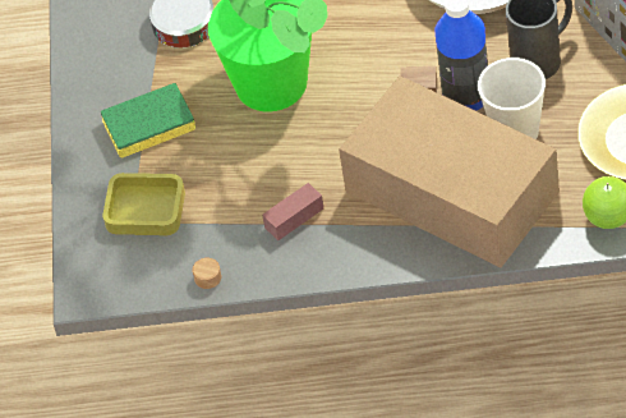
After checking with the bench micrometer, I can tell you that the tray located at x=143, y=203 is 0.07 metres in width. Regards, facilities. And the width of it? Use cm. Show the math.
Real size = 7.0 cm (your figure)
There's nothing to calculate: the width is 7.0 cm.
